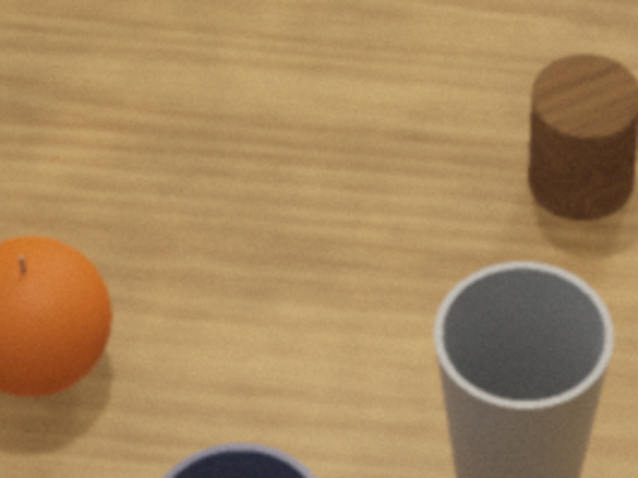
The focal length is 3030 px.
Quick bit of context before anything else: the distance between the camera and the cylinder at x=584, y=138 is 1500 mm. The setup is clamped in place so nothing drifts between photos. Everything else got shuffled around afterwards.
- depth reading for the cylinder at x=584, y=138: 1500 mm
